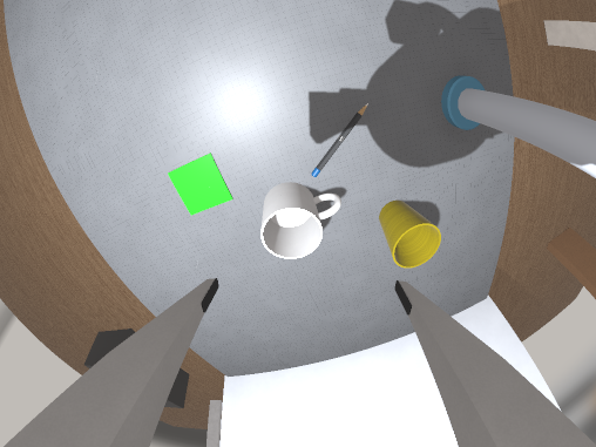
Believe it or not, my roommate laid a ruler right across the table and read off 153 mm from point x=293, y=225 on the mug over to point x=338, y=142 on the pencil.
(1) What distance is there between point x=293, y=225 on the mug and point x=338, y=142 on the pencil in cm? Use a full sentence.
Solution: Measured point to point, point x=293, y=225 on the mug and point x=338, y=142 on the pencil are 15.3 centimeters apart.
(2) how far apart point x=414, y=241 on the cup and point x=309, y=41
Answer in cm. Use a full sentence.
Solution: Measured in 3D, the distance from point x=414, y=241 on the cup to point x=309, y=41 is 34.6 centimeters.
